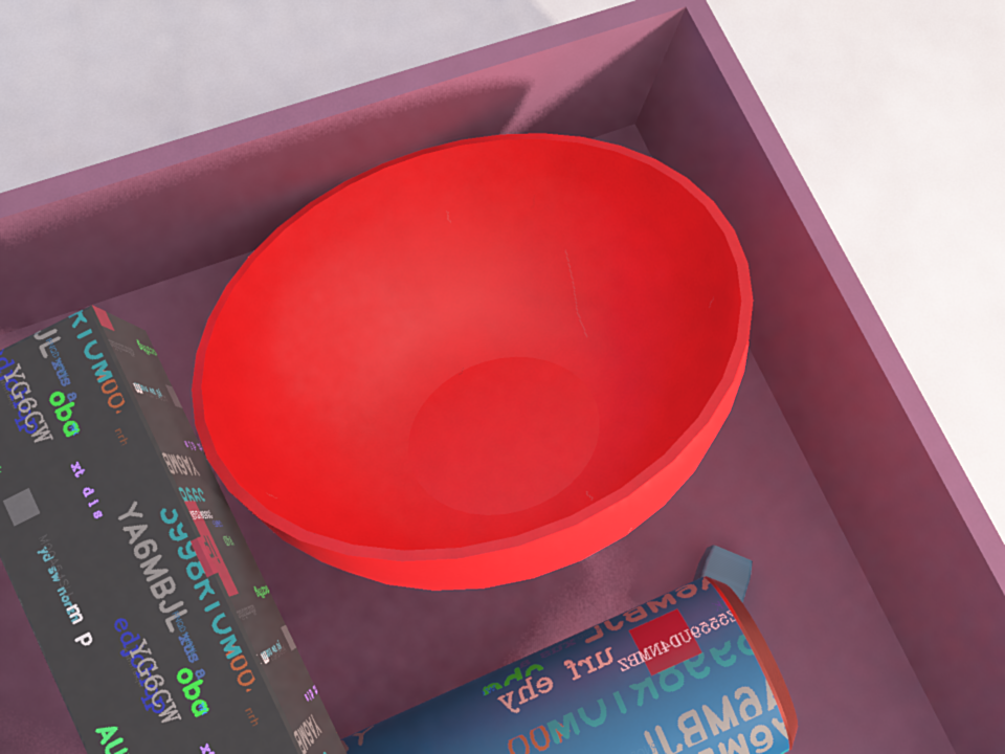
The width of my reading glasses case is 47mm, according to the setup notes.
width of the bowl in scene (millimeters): 157
